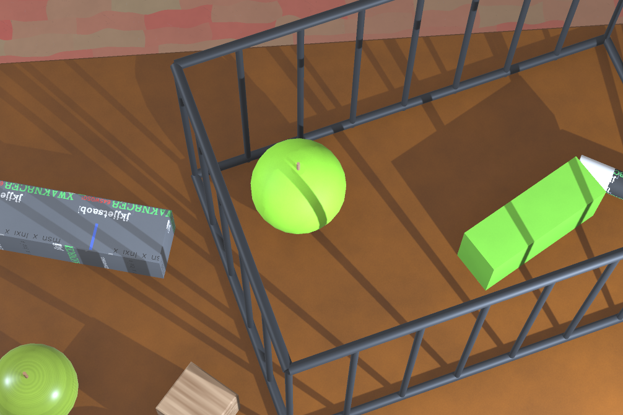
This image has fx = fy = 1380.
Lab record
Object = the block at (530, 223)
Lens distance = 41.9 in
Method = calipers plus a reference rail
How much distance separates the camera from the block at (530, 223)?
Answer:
41.9 in.
